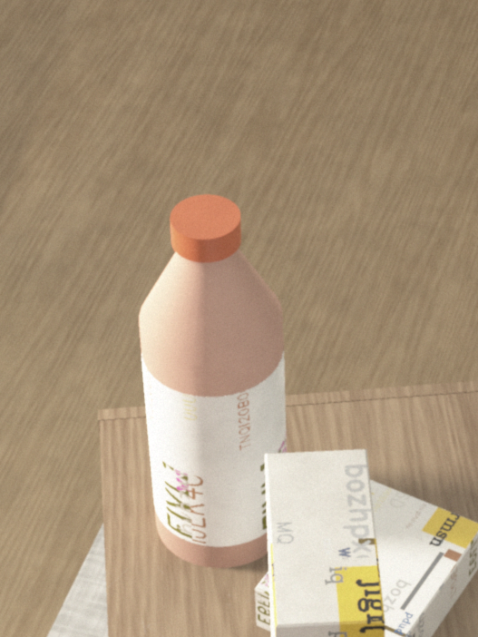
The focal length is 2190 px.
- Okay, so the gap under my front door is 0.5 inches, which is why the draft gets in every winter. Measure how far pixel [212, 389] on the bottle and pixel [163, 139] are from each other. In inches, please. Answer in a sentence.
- The Euclidean distance from pixel [212, 389] on the bottle to pixel [163, 139] measures 107.9 inches.
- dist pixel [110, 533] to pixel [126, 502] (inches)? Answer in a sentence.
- A string stretched from pixel [110, 533] to pixel [126, 502] would measure 0.8 inches.
